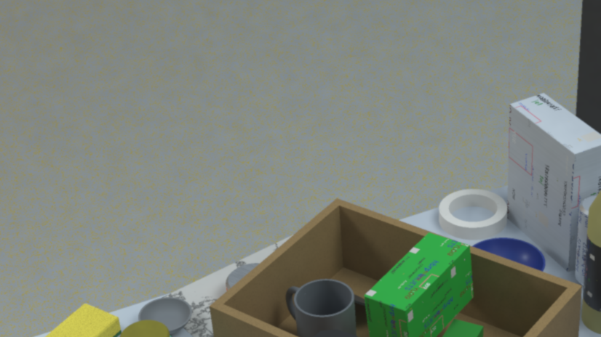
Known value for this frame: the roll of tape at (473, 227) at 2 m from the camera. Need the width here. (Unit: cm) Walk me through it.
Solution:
Distance from the camera = 200.0 cm (your figure)
Edge pixels: (439, 214), (506, 214)
Span in the image = 506 - 439 = 67 px
Focal length ≈ 1320 px
Actual span = distance from the camera · span in the image / focal length = 200.0 · 67 / 1320 = 10.2 cm
